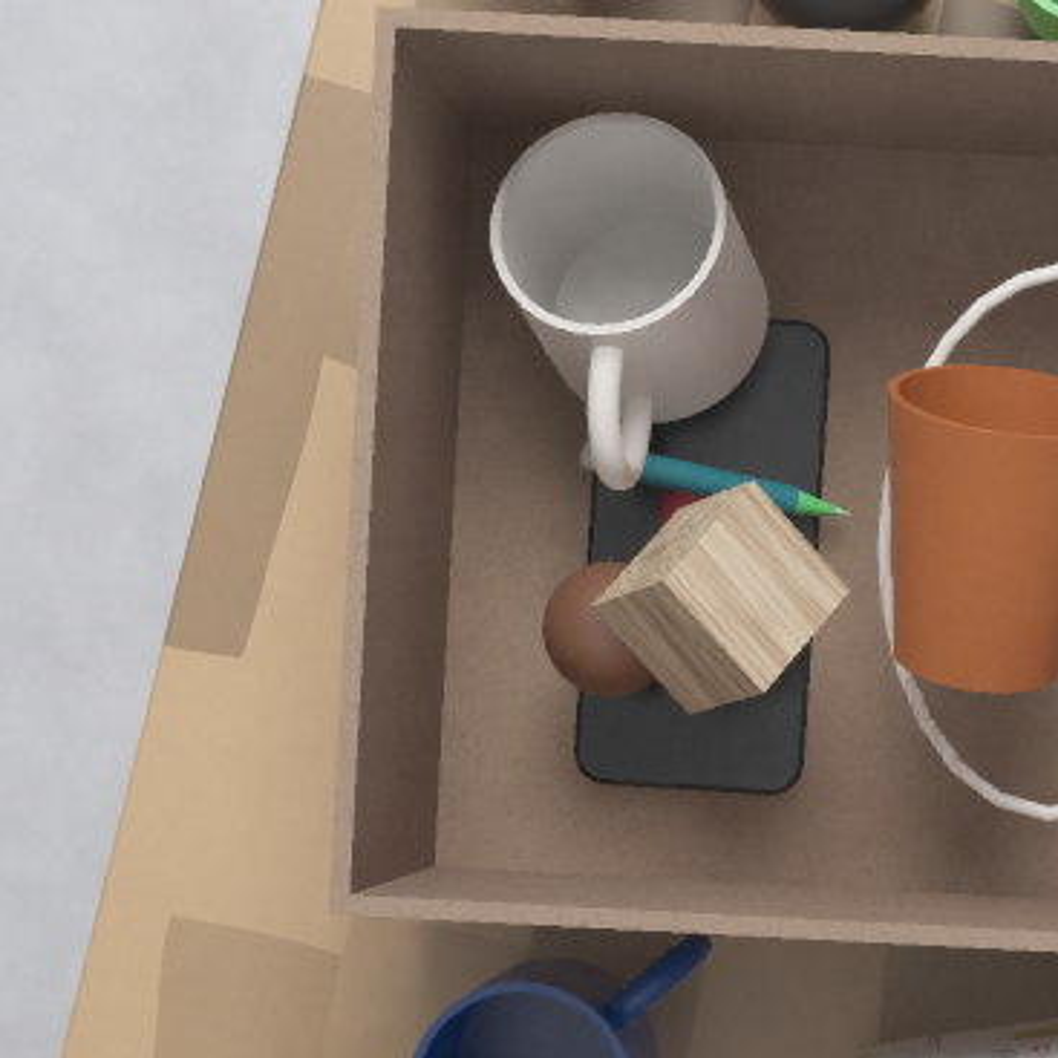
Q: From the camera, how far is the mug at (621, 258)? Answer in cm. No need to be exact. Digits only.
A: 111
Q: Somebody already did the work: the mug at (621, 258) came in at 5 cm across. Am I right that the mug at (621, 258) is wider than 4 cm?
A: Yes
